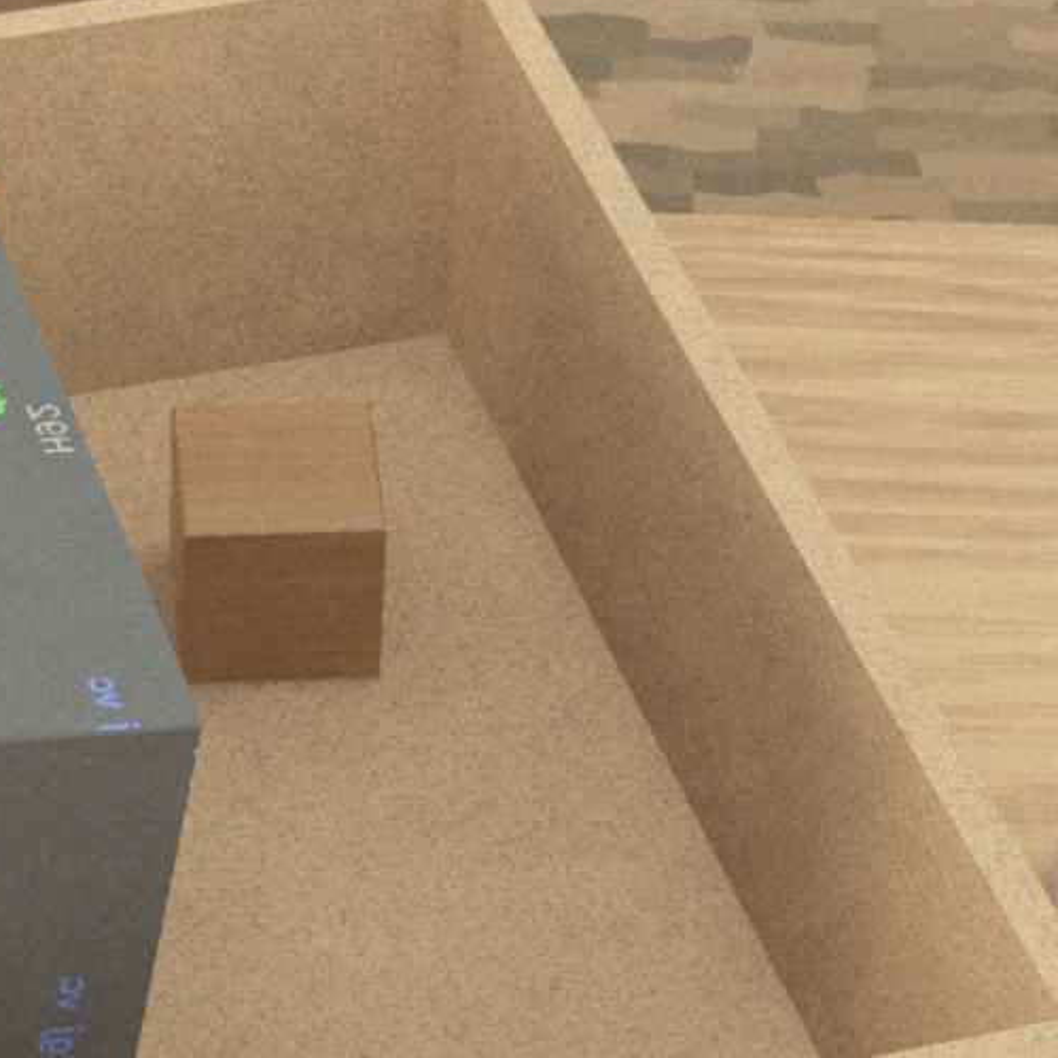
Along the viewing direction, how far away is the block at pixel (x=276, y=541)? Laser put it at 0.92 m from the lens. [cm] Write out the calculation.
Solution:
Distance from the camera = 92.0 cm (your figure)
So the depth is 92.0 cm.
